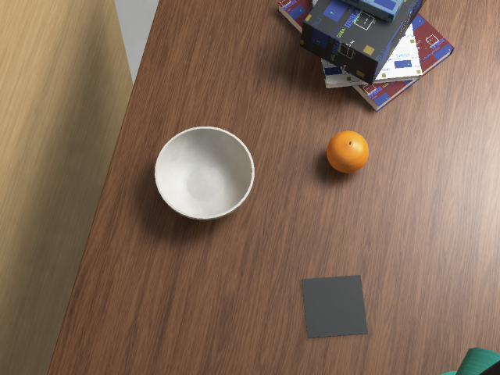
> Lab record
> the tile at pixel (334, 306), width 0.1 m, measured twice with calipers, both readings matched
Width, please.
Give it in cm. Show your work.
True size ≈ 10.0 cm (your figure)
No estimate is needed, so the answer is 10.0 cm.
